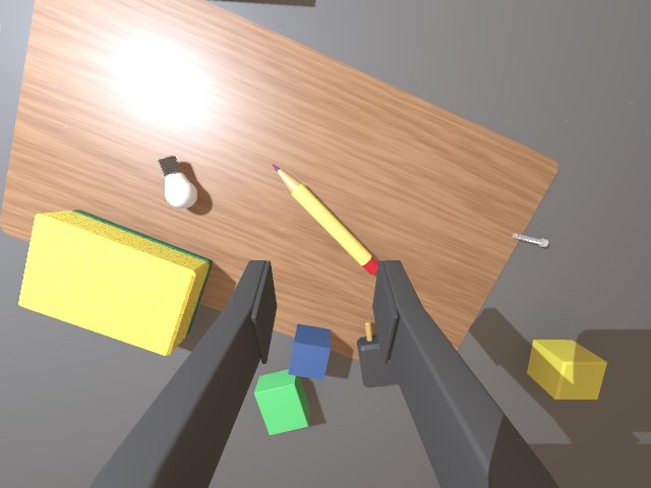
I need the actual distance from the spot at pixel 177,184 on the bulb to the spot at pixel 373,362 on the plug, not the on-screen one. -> 7.6 in
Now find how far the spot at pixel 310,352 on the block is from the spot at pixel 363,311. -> 2.1 in
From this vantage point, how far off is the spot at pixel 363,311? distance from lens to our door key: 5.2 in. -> 8.8 in
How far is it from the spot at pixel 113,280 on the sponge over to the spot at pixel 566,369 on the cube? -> 12.8 in
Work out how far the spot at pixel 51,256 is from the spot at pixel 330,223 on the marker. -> 7.3 in
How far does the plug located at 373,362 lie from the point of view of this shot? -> 8.5 in
